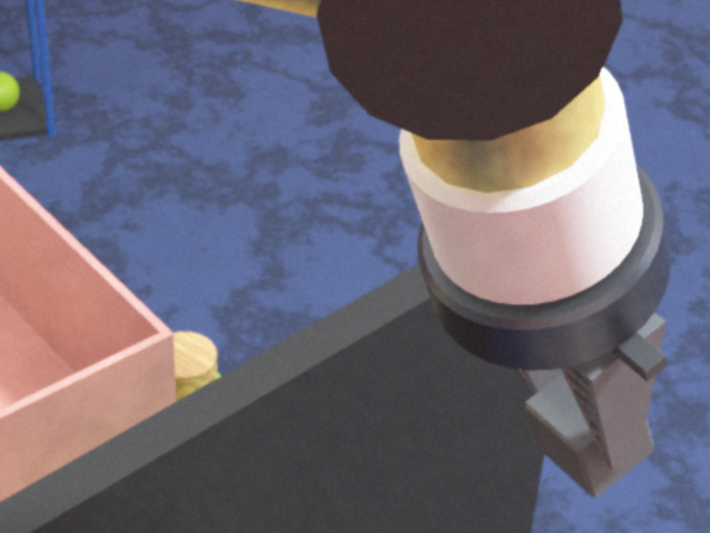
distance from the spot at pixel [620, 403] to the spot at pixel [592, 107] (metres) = 0.13
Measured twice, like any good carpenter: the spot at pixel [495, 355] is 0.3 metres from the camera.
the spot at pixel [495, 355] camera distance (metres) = 0.3
